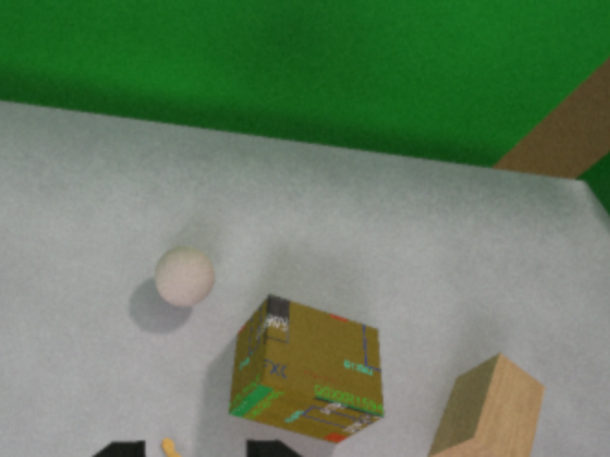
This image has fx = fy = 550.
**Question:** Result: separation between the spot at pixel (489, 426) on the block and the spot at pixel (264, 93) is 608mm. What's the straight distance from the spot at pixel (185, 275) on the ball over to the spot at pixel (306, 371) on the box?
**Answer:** 137mm

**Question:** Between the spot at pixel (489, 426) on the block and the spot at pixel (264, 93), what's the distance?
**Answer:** 608mm, going by the figure you gave.

